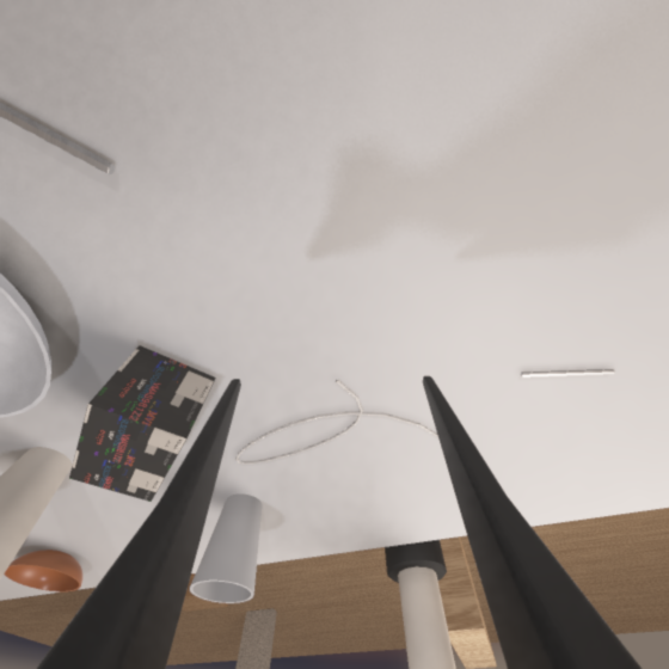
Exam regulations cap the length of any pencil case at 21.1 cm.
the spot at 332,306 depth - 24.2 cm
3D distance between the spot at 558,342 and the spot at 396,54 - 23.2 cm
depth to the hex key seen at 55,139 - 17.7 cm
